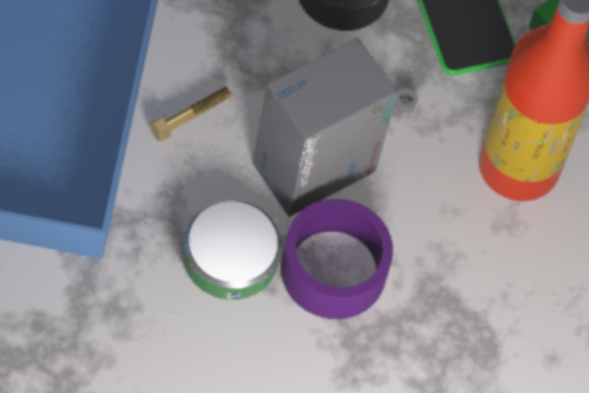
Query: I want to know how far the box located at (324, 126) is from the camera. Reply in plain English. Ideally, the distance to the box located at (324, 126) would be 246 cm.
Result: The distance between the lens and the box located at (324, 126) is 250 cm.
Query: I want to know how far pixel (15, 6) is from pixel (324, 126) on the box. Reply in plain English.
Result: The Euclidean distance from pixel (324, 126) on the box to pixel (15, 6) measures 36 cm.
